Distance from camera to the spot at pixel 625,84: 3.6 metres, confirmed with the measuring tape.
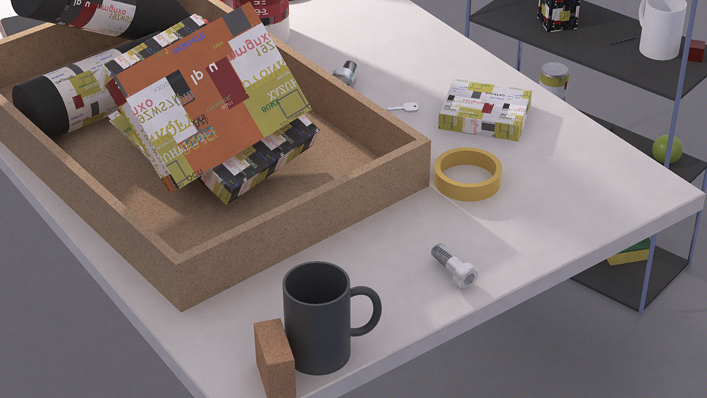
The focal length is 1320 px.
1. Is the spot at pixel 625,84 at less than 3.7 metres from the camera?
Yes.
